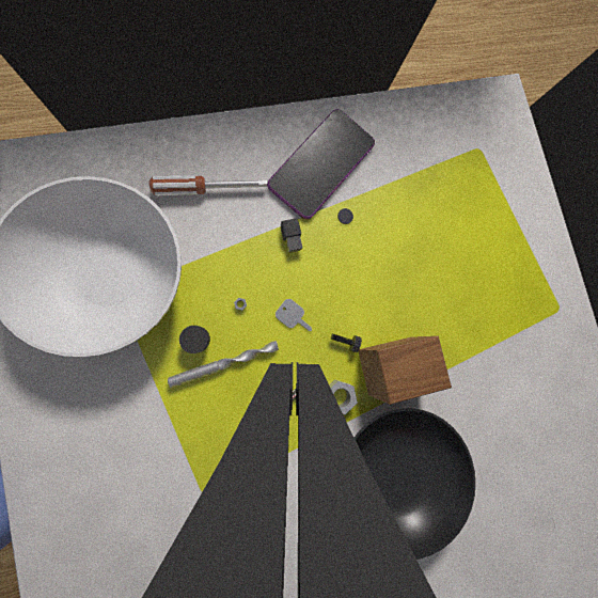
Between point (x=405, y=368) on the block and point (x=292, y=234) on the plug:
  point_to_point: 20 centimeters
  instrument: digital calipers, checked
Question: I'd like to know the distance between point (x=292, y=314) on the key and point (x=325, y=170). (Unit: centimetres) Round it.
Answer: 19

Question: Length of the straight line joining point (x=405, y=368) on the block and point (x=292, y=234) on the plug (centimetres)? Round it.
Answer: 20

